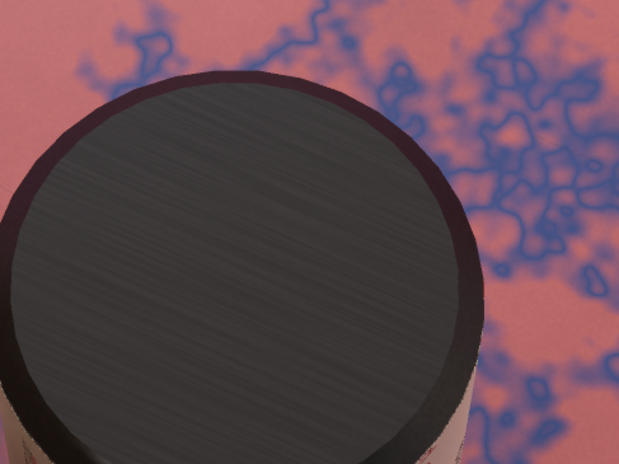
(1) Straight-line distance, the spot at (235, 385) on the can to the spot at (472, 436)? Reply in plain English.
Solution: Just about 0.122 metres.
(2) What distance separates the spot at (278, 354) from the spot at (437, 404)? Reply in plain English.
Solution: Roughly 0.024 metres in a straight line.
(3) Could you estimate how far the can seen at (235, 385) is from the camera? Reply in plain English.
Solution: Its depth is about 0.525 metres.
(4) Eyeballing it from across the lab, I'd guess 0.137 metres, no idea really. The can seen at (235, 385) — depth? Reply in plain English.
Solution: Maybe 0.525 metres.
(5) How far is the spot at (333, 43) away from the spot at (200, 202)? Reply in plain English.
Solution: Estimated: 0.138 metres.
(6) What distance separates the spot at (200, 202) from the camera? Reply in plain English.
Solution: Maybe 0.537 metres.
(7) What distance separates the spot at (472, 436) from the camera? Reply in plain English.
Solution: Roughly 0.64 metres.
